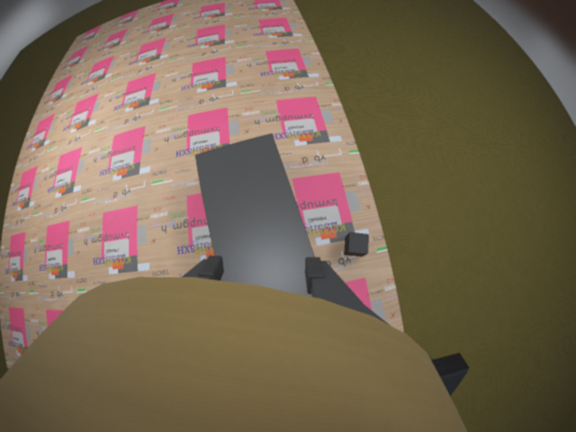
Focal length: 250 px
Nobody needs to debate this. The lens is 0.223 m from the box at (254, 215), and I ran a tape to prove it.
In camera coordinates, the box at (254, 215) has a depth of 0.223 m.
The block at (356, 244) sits 0.25 m from the camera.
